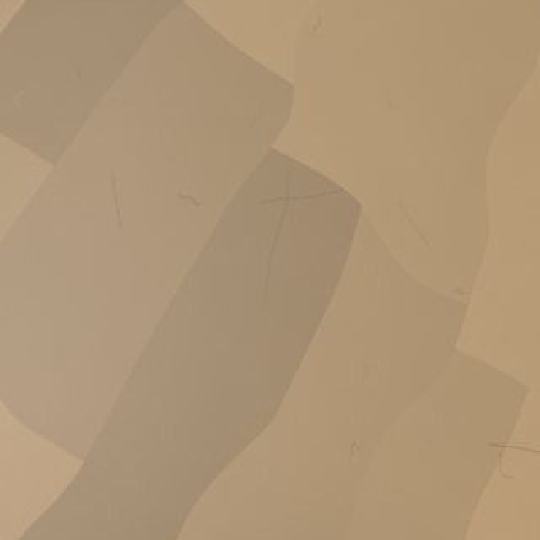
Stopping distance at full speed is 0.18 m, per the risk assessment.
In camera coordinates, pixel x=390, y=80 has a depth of 0.16 m.
